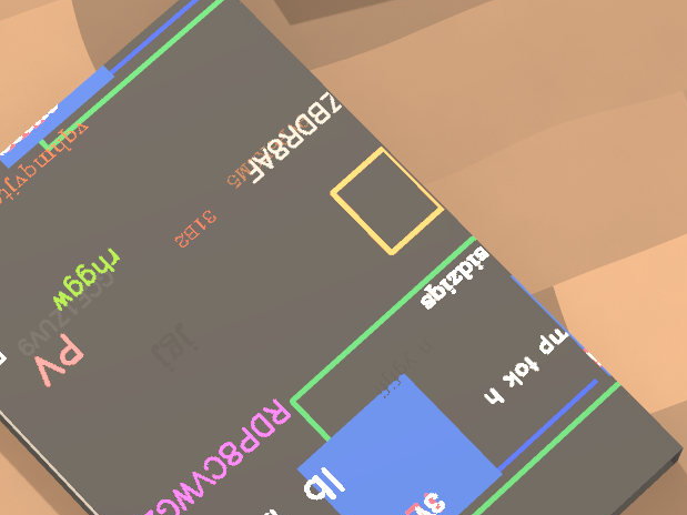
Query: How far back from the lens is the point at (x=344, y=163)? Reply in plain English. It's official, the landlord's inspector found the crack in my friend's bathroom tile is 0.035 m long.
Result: The distance between the lens and the point at (x=344, y=163) is 1.41 m.
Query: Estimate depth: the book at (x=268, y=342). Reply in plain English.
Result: The distance between the lens and the book at (x=268, y=342) is 1.39 m.
